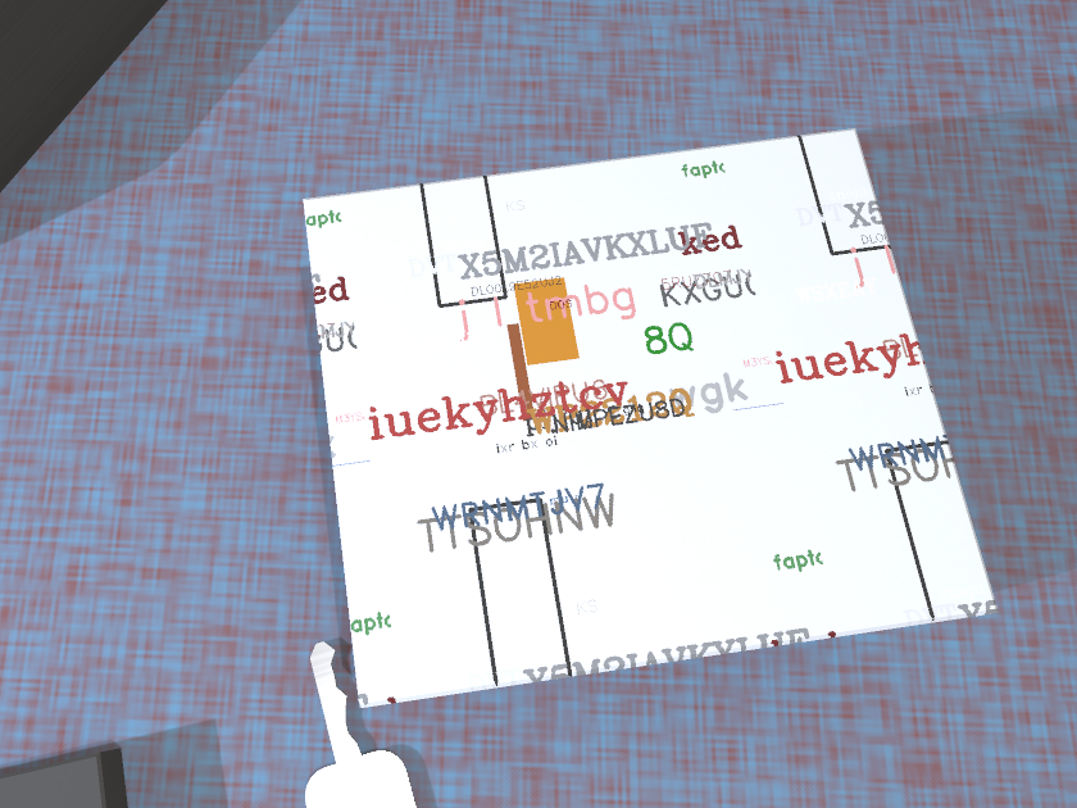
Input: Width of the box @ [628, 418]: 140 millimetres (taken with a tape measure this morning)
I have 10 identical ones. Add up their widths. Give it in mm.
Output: 1400
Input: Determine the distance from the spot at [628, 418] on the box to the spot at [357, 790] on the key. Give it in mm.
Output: 135
